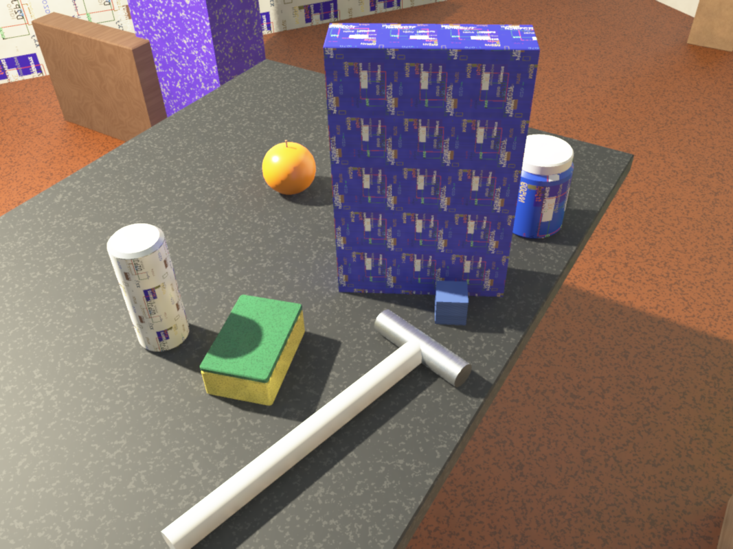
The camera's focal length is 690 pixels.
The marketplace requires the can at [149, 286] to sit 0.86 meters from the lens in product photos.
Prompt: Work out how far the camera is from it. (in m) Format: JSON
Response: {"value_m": 0.661}

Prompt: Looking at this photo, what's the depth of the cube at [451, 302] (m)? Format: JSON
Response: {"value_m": 0.725}

